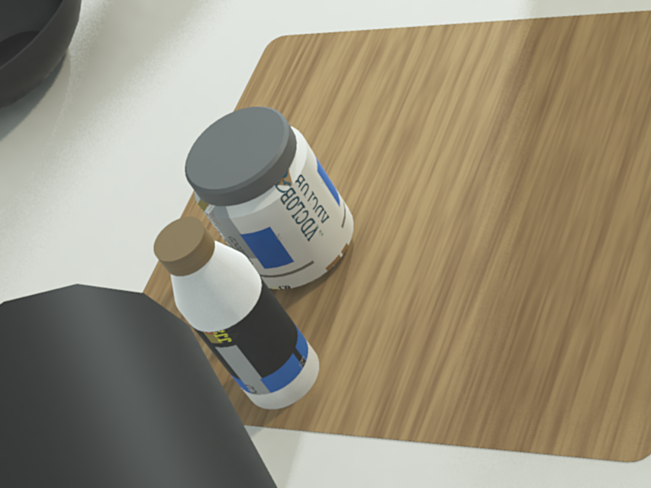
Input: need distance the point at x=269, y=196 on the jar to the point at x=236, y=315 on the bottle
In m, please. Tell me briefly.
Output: Looks like 0.087 m.
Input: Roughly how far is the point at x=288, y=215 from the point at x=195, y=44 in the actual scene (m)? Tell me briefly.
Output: Around 0.299 m, point to point.
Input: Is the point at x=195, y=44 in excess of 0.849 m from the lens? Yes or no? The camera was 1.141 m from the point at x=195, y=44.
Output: yes
